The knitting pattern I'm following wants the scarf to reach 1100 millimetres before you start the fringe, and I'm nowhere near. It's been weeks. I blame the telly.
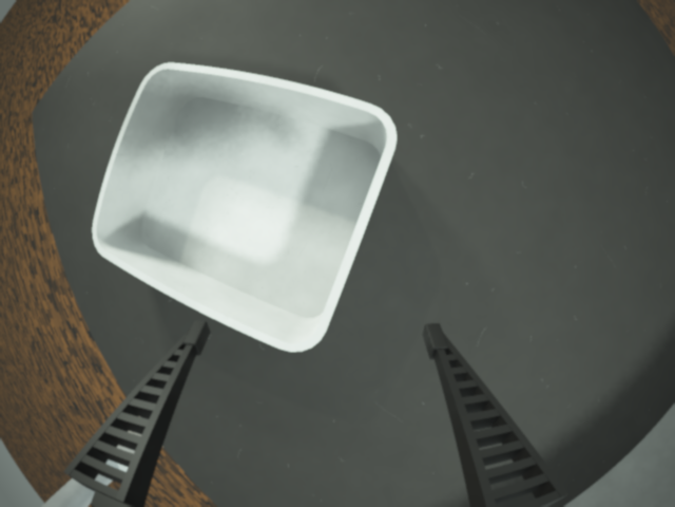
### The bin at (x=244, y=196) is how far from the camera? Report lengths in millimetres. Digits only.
280

